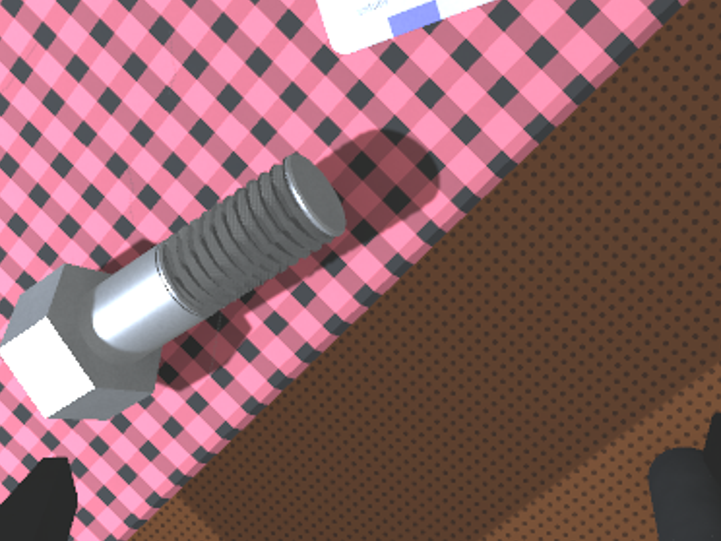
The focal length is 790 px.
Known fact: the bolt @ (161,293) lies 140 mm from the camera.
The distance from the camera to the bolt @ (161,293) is 140 mm.
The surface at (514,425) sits 891 mm from the camera.
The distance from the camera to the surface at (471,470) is 918 mm.
